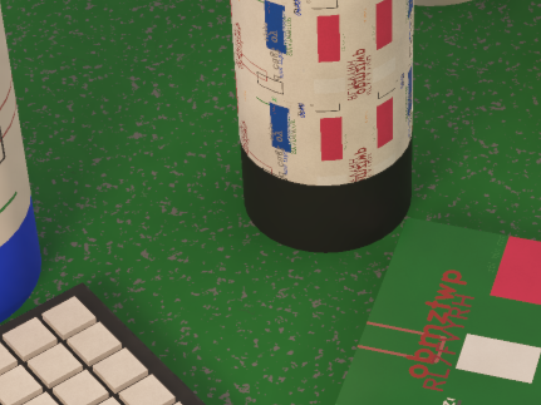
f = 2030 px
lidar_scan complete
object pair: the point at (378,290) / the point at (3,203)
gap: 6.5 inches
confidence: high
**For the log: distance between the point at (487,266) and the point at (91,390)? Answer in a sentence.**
A string stretched from the point at (487,266) to the point at (91,390) would measure 7 inches.

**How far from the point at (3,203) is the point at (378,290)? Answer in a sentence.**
In the real scene, the point at (378,290) and the point at (3,203) are separated by 6.5 inches, point to point.

